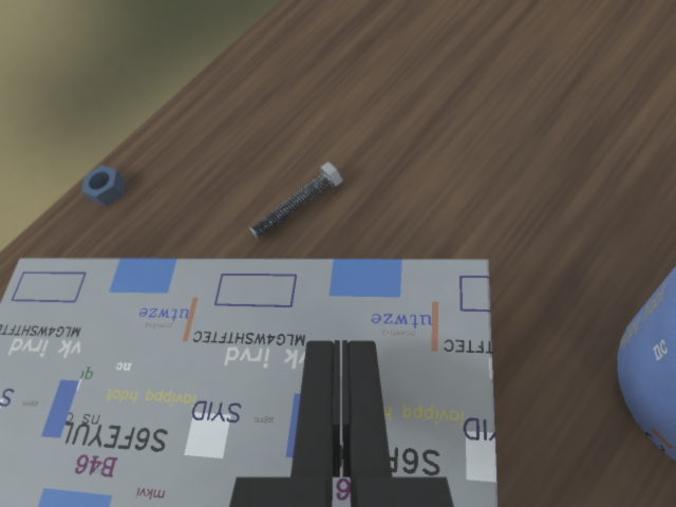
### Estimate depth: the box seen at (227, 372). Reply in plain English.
The camera depth at the box seen at (227, 372) is 19.6 centimetres.

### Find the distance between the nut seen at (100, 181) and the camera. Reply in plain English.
The camera sees the nut seen at (100, 181) at a depth of 30.6 centimetres.

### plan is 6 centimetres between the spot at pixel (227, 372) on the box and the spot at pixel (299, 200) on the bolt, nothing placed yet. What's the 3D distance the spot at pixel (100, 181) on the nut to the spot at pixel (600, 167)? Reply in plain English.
The direct distance between the spot at pixel (100, 181) on the nut and the spot at pixel (600, 167) works out to 26.9 centimetres.

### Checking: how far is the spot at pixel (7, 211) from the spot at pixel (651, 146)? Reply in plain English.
A straight line from the spot at pixel (7, 211) to the spot at pixel (651, 146) would be 181.4 centimetres long.

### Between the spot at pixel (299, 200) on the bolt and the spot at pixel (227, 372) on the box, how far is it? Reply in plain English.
The distance from the spot at pixel (227, 372) on the box to the spot at pixel (299, 200) on the bolt is 10.3 centimetres.

